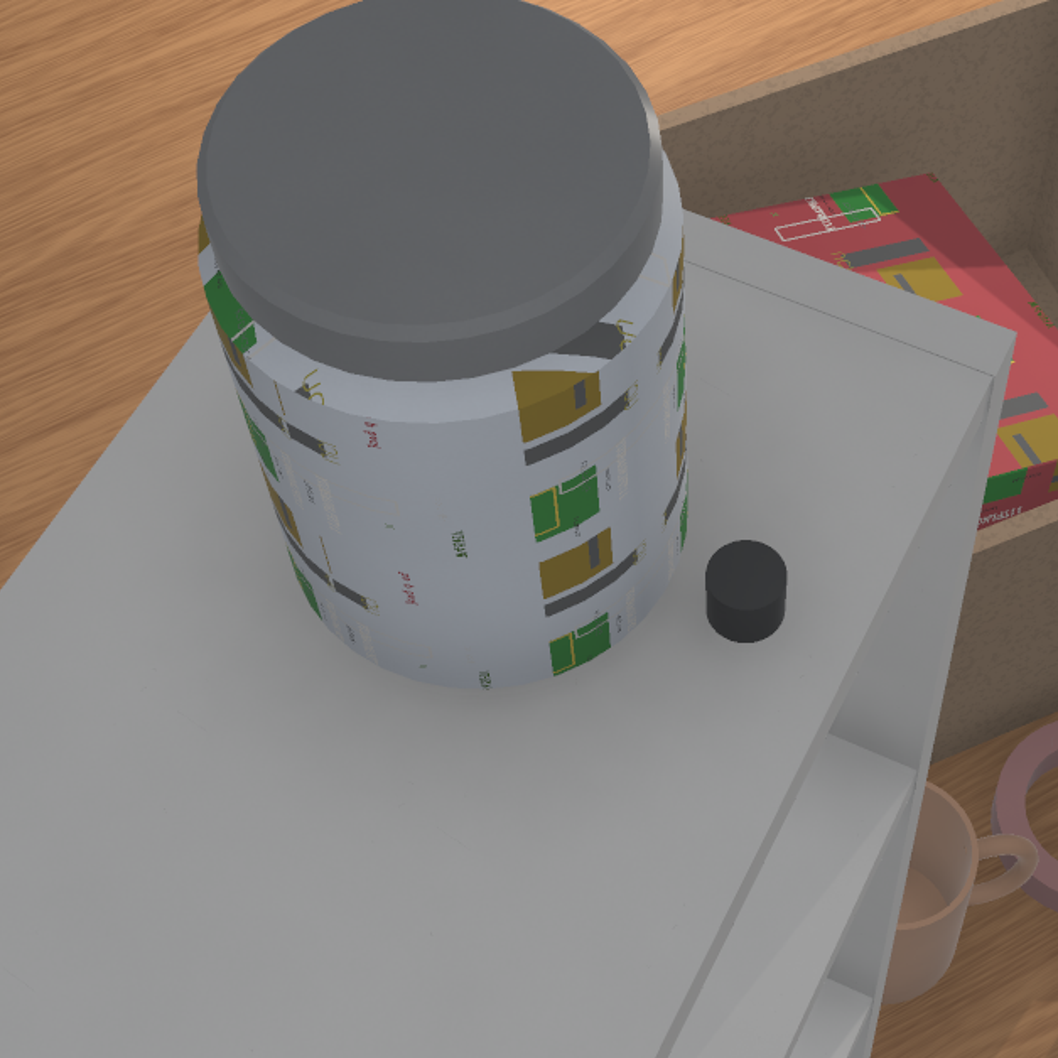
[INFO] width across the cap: 1.7 cm
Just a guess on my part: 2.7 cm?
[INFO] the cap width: 1.7 cm
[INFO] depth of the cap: 44.6 cm
